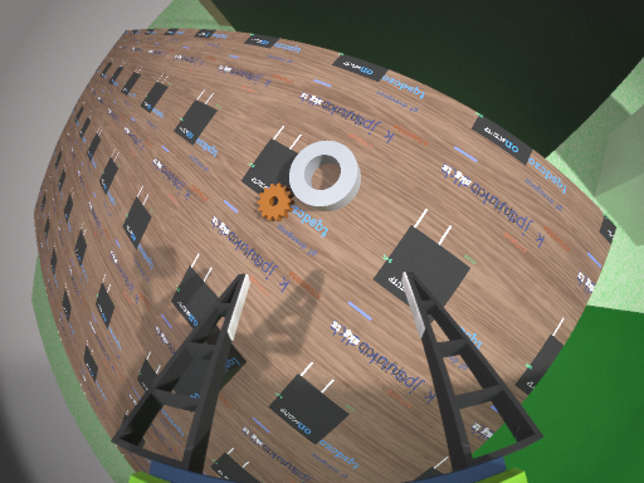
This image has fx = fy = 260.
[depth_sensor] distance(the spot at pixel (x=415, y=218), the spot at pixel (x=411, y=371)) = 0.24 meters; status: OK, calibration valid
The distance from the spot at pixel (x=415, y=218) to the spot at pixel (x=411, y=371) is 0.24 meters.
